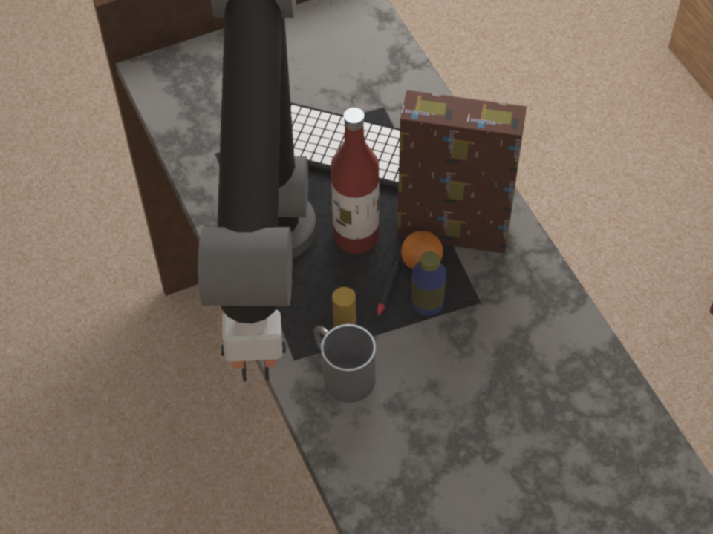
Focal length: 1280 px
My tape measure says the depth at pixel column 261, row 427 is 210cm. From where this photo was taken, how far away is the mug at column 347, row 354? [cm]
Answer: Approx. 149cm
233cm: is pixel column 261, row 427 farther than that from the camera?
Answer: No
